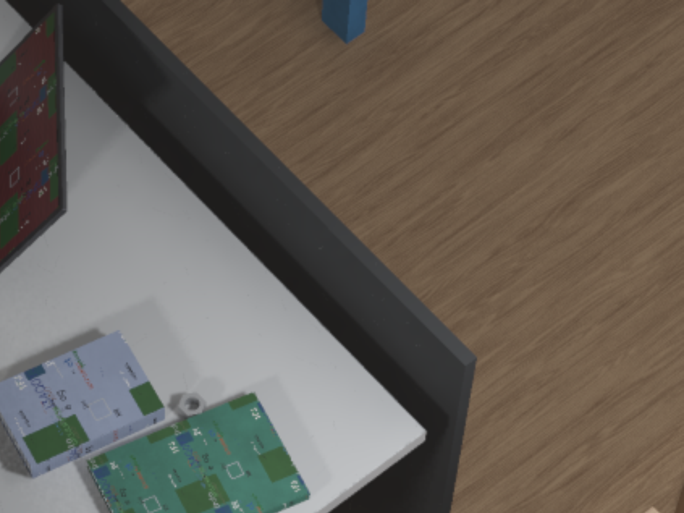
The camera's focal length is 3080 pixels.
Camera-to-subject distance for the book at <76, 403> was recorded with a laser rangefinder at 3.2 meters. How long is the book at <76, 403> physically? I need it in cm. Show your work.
Distance from the camera ≈ 320.0 cm (as stated)
Edges: (8, 434), (143, 373)
Span in the image = √((143 - 8)² + (434 - 373)²) = 148 px
Physical span = distance from the camera × span in the image / focal length = 320.0 × 148 / 3080 = 15.4 cm
